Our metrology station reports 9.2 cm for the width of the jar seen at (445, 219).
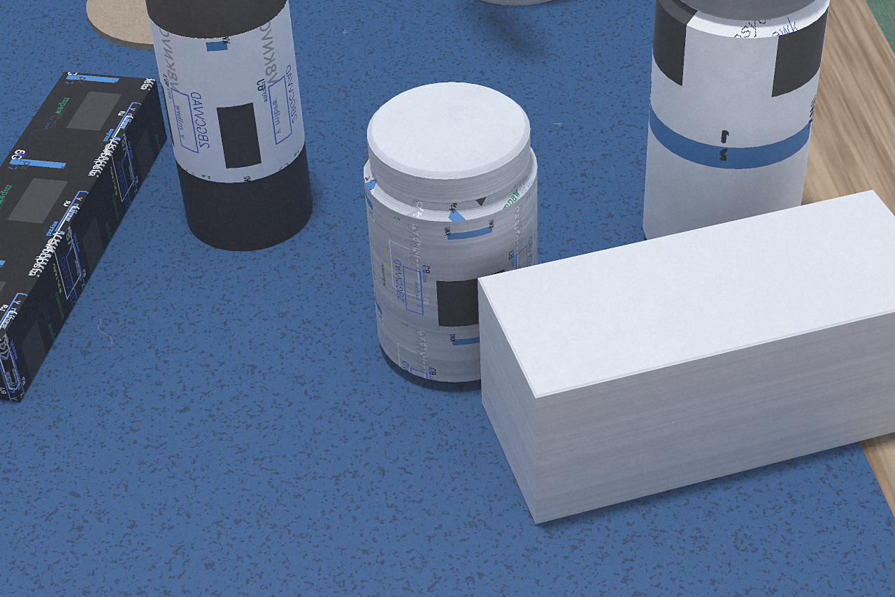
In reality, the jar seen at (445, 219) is 9.2 cm wide.
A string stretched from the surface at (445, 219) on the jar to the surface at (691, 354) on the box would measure 14.5 cm.
